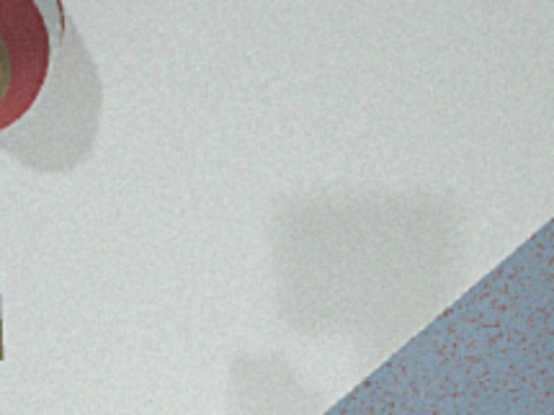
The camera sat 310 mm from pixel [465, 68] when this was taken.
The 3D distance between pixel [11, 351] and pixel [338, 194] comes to 146 mm.
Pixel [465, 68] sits 310 mm from the camera.
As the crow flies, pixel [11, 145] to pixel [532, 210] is 201 mm.
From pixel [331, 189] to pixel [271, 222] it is 26 mm.
